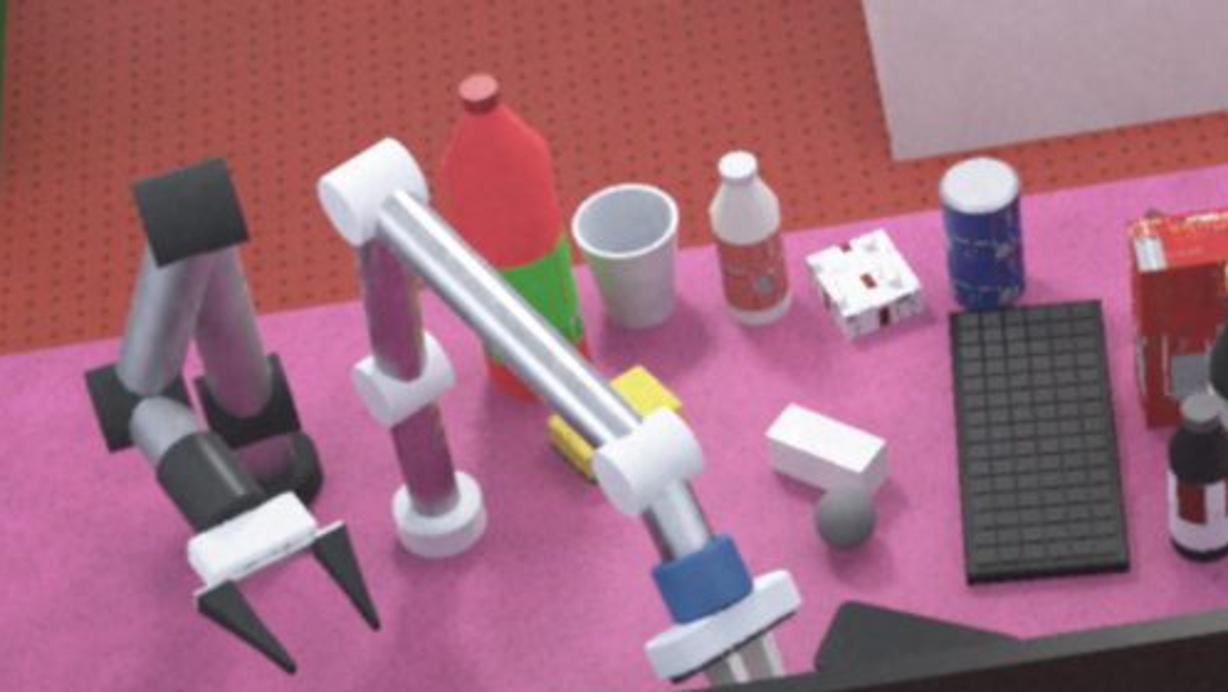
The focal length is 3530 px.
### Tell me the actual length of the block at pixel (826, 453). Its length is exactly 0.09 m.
It's 0.09 m.

